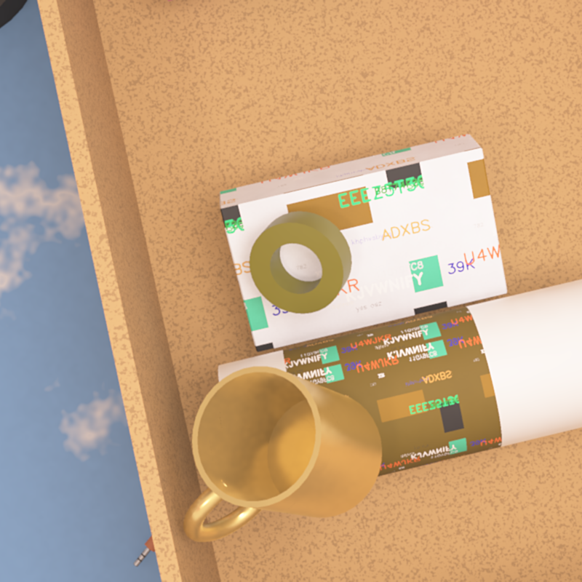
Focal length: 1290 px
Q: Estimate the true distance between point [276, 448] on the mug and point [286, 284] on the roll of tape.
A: From point [276, 448] on the mug to point [286, 284] on the roll of tape it is 100 mm.
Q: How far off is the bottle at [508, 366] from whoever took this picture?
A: The distance between the lens and the bottle at [508, 366] is 748 mm.
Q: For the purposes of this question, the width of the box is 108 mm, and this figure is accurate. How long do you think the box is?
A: The overall length of the box works out to 171 mm.
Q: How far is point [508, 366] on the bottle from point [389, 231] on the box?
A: The segment joining point [508, 366] on the bottle and point [389, 231] on the box has a length of 118 mm.
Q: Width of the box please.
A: In reality, the box is 108 mm wide.
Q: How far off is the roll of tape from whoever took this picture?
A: Relative to the camera, the roll of tape sits at a depth of 821 mm.
